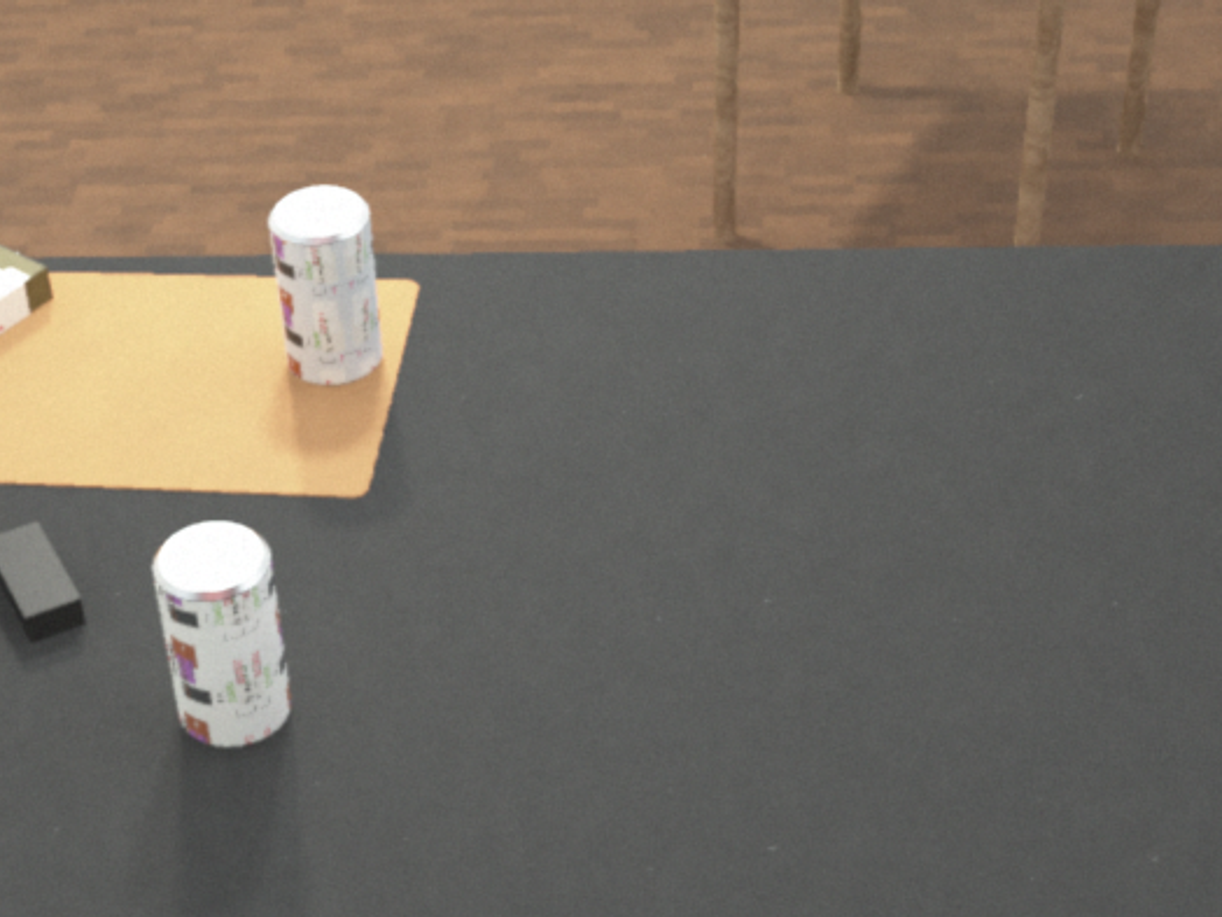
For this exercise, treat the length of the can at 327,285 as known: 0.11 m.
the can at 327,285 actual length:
0.11 m.
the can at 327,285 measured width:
0.05 m.
